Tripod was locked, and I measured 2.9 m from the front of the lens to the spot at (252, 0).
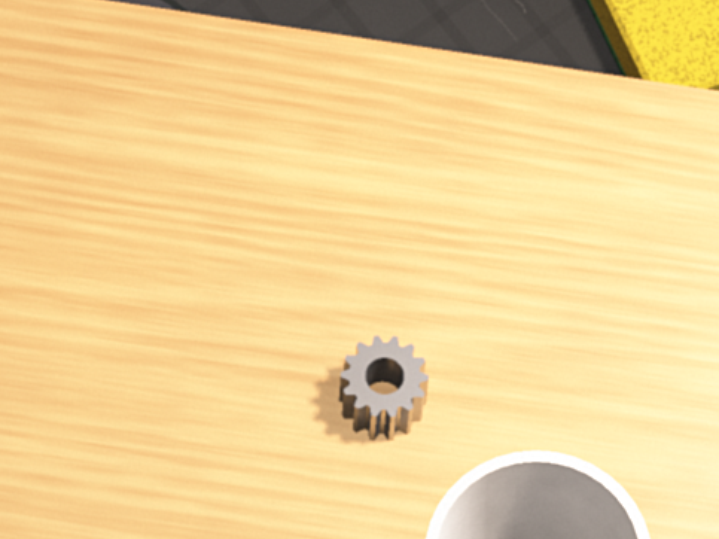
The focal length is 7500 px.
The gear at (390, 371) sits 2.38 m from the camera.
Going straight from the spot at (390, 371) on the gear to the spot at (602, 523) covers 0.12 m.
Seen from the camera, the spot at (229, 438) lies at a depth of 2.38 m.
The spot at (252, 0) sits 2.9 m from the camera.
